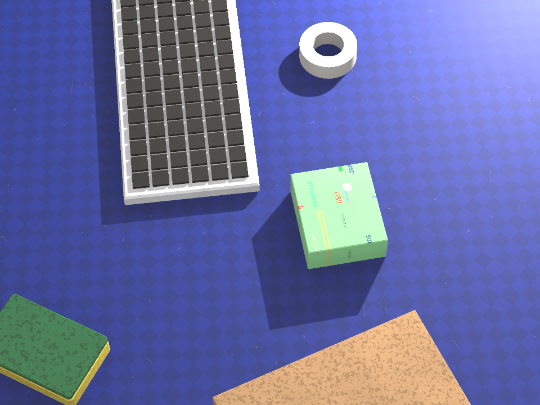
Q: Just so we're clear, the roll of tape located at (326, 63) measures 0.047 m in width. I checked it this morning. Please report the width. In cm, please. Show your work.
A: Real size ≈ 4.7 cm (your figure)
Answer: 4.7 cm
